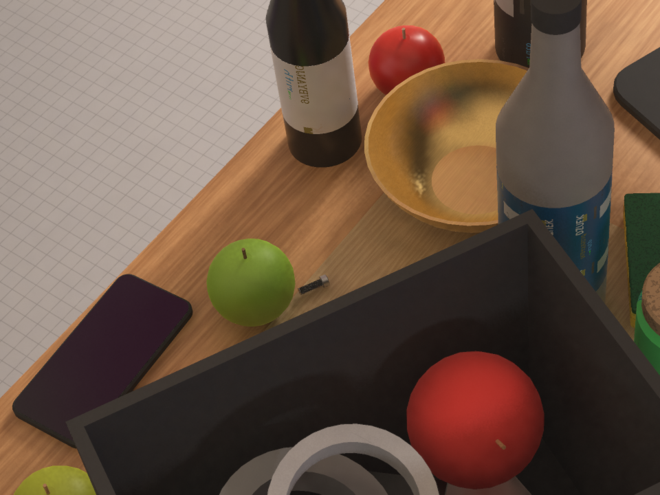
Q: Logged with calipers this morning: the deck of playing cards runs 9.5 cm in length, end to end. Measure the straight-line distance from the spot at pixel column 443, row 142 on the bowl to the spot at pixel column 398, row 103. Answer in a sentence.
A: Measured point to point, the spot at pixel column 443, row 142 on the bowl and the spot at pixel column 398, row 103 are 5 cm apart.
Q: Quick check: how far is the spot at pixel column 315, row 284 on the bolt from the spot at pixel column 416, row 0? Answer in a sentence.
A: As the crow flies, the spot at pixel column 315, row 284 on the bolt to the spot at pixel column 416, row 0 is 31.5 cm.
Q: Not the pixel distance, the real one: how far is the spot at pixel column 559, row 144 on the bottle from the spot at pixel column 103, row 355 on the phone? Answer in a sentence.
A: A straight line from the spot at pixel column 559, row 144 on the bottle to the spot at pixel column 103, row 355 on the phone would be 38.4 cm long.
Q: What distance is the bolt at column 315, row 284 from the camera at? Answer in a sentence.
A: The bolt at column 315, row 284 is at a depth of 123.2 cm.
